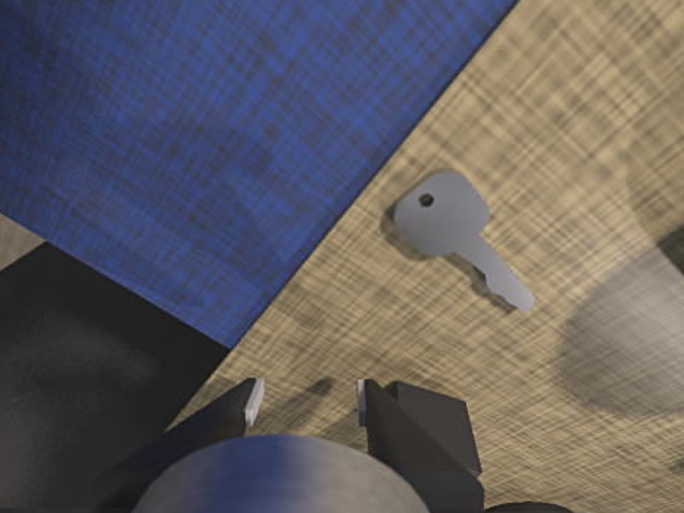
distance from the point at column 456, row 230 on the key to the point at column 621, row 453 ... 14.2 centimetres.
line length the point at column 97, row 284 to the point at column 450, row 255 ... 50.9 centimetres.
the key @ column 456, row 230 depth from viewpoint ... 9.7 centimetres.
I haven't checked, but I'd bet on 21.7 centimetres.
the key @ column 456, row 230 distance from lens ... 9.7 centimetres.
